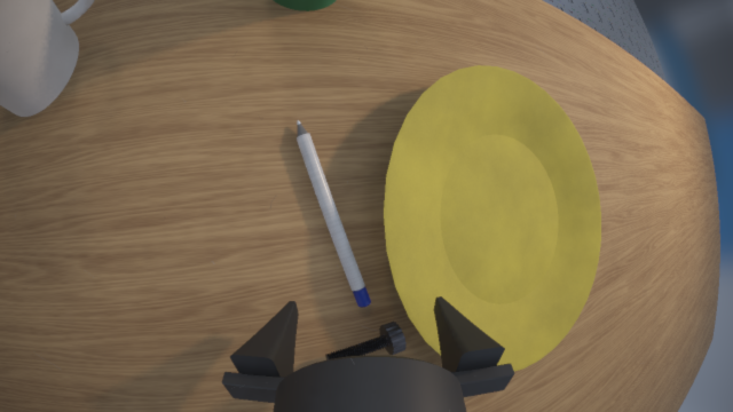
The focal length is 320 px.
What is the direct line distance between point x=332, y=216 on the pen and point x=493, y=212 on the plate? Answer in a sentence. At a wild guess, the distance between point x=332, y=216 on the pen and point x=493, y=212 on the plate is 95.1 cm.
Taking depth into account, point x=332, y=216 on the pen and point x=493, y=212 on the plate are 11.7 cm apart.
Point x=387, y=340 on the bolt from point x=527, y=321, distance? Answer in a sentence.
As the crow flies, point x=387, y=340 on the bolt to point x=527, y=321 is 12.1 cm.
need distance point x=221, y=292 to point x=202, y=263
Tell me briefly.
Going straight from point x=221, y=292 to point x=202, y=263 covers 1.9 cm.
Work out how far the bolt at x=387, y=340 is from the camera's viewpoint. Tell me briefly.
The bolt at x=387, y=340 sits 16.8 cm from the camera.
